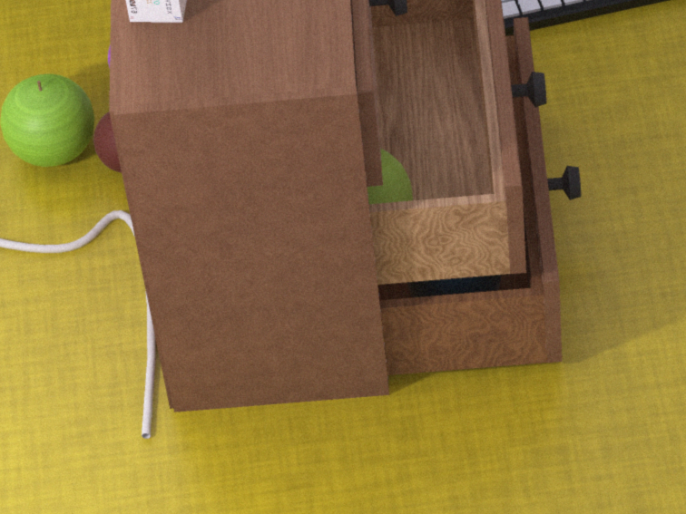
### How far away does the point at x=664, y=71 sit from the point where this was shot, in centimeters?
246cm

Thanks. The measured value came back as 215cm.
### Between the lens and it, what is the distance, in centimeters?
215cm

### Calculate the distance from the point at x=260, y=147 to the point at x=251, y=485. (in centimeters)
27cm

